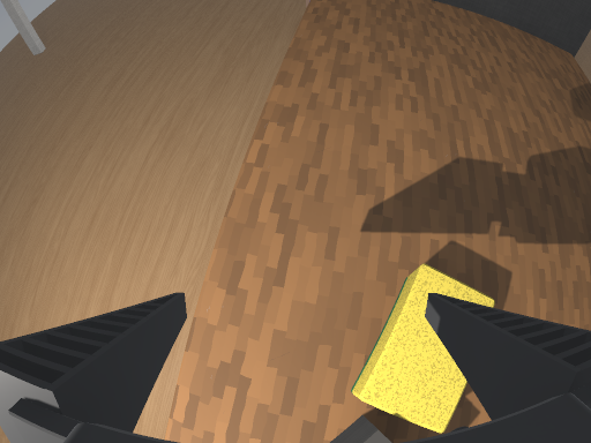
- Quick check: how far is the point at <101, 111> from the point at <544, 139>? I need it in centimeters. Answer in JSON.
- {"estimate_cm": 165.2}
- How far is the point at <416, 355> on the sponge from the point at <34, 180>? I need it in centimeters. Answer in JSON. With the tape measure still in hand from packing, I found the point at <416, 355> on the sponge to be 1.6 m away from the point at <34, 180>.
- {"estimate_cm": 160}
